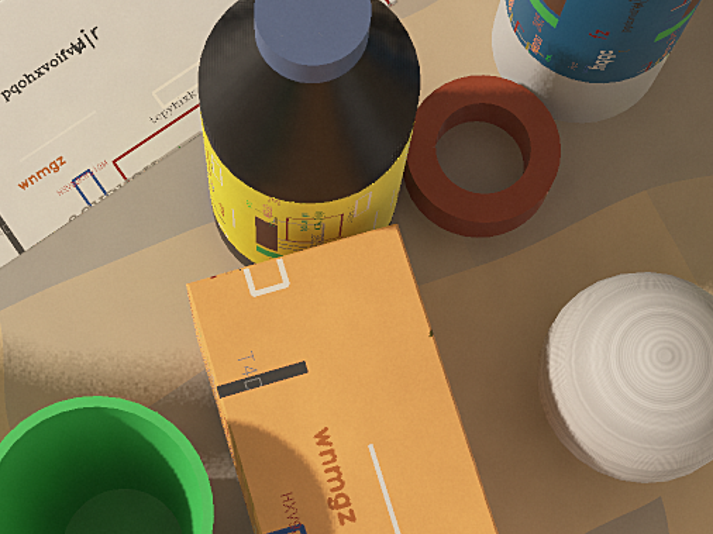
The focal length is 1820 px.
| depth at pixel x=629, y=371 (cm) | 55 |
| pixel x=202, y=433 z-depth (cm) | 61 |
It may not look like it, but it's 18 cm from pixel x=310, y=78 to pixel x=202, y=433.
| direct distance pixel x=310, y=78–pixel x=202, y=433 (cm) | 18 |
